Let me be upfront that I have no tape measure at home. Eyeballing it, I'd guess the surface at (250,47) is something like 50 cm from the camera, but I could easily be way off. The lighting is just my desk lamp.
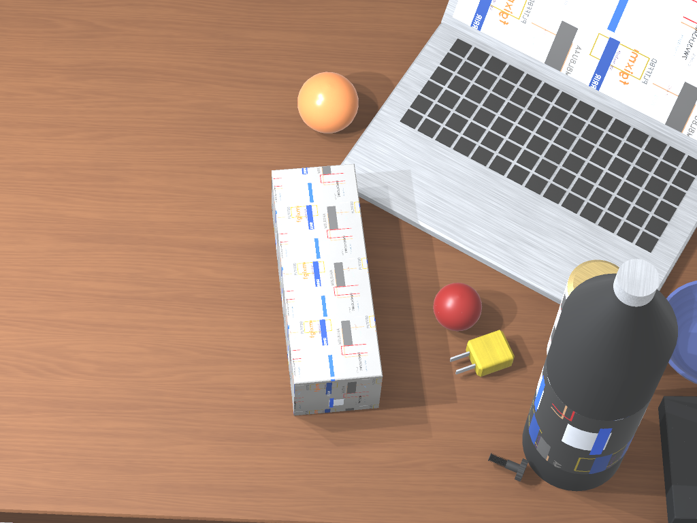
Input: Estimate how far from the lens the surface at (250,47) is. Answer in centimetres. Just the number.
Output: 169
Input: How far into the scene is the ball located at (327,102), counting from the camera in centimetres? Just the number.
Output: 161
